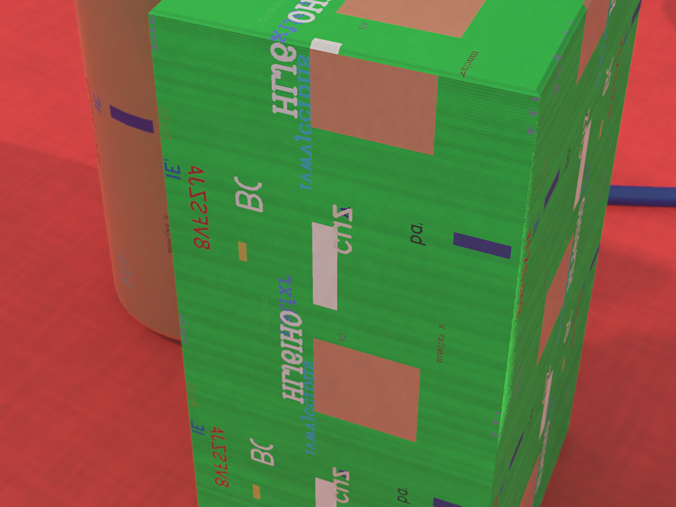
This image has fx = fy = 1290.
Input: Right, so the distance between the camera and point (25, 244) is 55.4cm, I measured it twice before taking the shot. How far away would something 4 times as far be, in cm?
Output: 221.6cm
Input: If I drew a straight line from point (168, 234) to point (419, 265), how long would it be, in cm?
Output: 19.6cm
